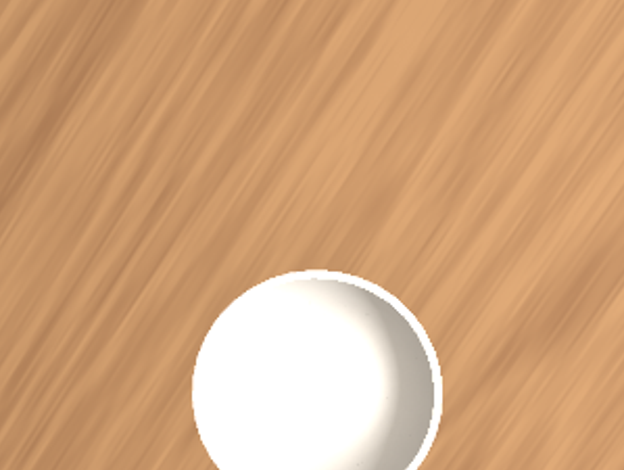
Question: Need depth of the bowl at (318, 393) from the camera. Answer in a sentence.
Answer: The range from the camera to the bowl at (318, 393) is 341 mm.

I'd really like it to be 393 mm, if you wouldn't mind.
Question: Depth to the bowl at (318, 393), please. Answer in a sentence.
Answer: Along the camera's viewing axis, the bowl at (318, 393) is 341 mm out.

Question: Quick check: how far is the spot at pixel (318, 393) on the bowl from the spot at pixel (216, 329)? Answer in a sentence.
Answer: Taking depth into account, the spot at pixel (318, 393) on the bowl and the spot at pixel (216, 329) are 52 mm apart.

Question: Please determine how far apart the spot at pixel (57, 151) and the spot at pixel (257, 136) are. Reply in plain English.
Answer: Straight-line distance, the spot at pixel (57, 151) to the spot at pixel (257, 136): 81 mm.

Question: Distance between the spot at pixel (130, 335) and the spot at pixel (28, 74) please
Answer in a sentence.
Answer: The spot at pixel (130, 335) and the spot at pixel (28, 74) are 113 mm apart.

